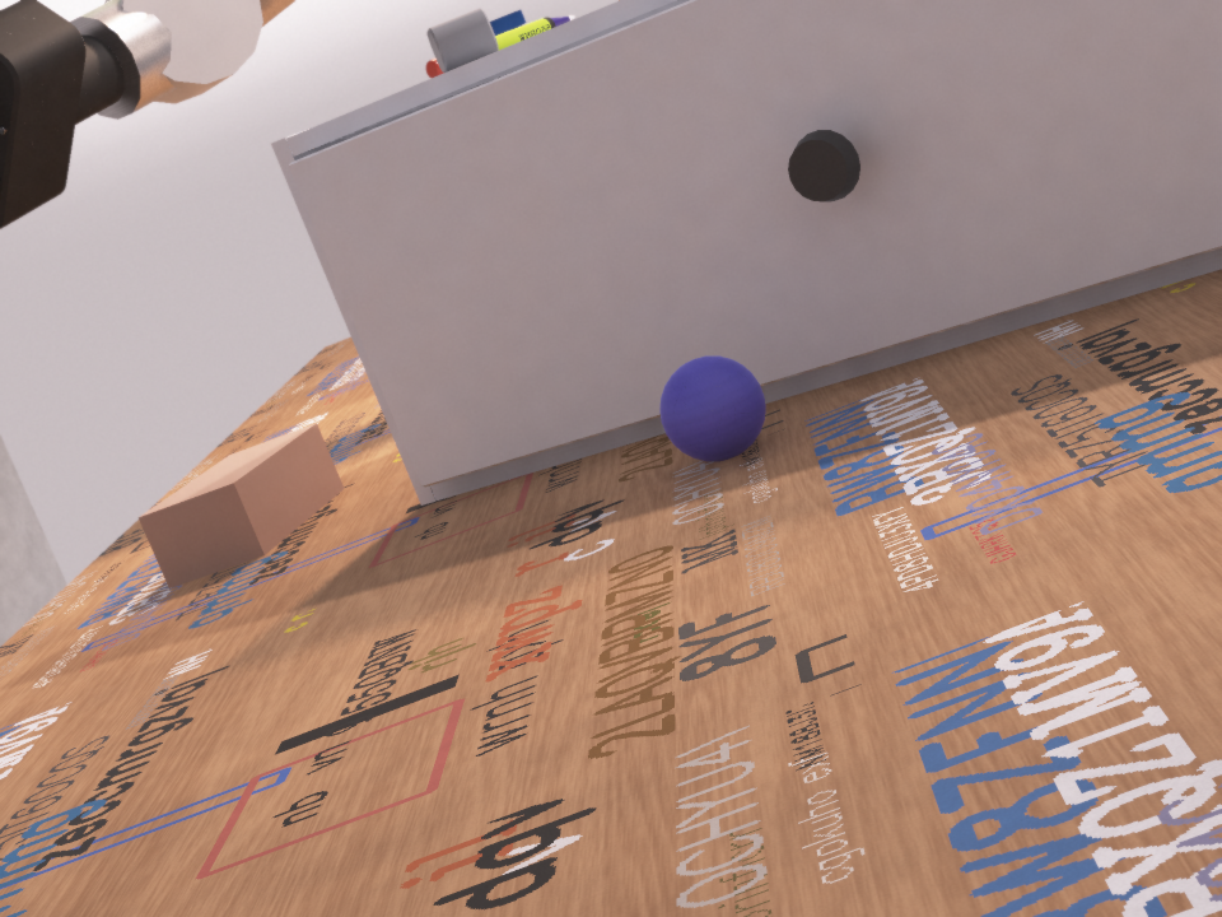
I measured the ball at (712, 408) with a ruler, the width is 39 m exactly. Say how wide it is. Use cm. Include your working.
39 m can't be right, so I'll go by the picture.
Distance from the camera ≈ 86.7 cm
Opposite edges: (675, 445), (749, 371)
Span in pixels = √((749 - 675)² + (445 - 371)²) = 105 px
Focal length ≈ 2330 px
Physical span = distance from the camera × span in pixels / focal length = 86.7 × 105 / 2330 = 3.9 cm
